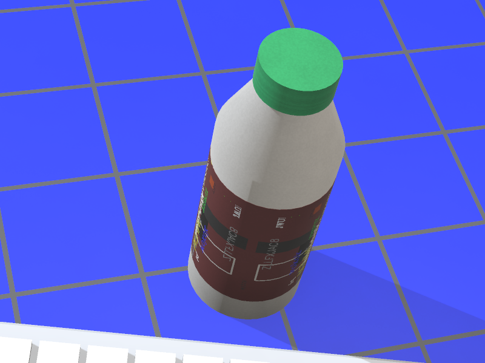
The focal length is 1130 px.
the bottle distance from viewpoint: 408 mm.
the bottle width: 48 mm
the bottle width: 48 mm.
